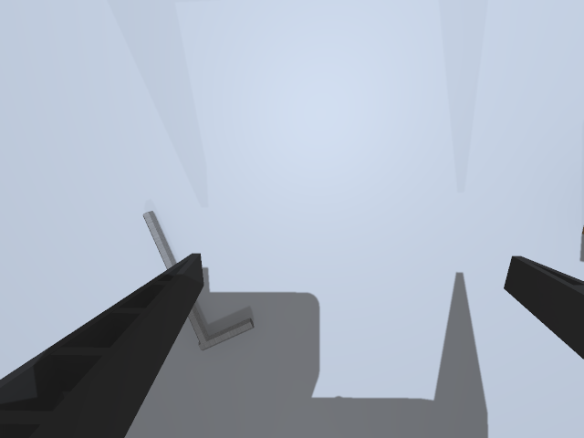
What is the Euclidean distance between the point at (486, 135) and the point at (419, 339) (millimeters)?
95 millimetres
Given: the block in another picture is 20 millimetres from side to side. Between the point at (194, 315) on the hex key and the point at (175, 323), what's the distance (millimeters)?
43 millimetres
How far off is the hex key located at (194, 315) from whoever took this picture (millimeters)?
122 millimetres
